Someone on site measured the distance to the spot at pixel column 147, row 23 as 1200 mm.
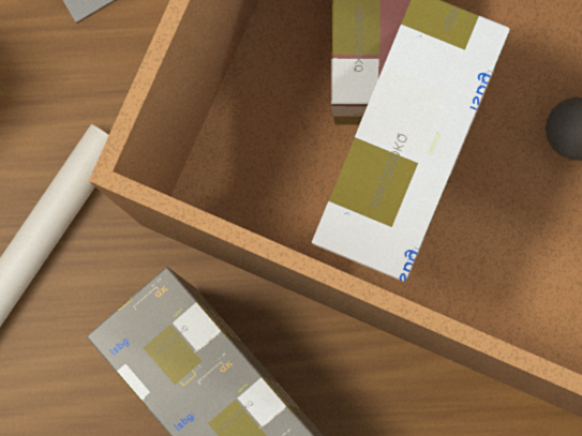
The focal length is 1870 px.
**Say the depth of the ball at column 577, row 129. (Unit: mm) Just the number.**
1137

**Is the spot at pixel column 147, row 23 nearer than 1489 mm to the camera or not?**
yes

